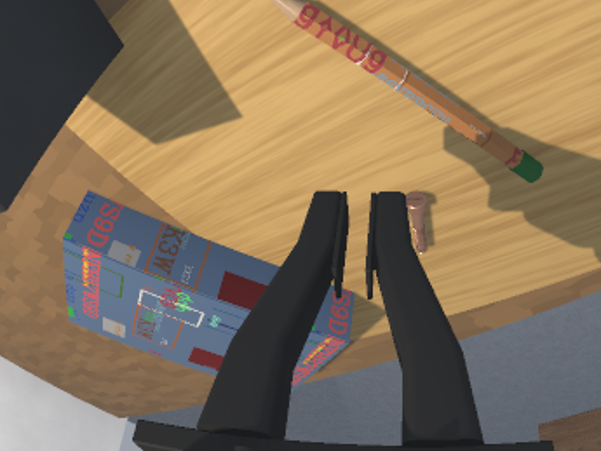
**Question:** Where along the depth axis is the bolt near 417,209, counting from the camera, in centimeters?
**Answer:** 23.3 cm.

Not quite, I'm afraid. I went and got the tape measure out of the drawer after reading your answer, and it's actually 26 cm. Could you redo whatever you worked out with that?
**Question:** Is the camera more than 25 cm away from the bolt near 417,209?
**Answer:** Yes.

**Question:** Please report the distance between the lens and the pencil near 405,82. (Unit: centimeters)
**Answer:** 20.3 cm.

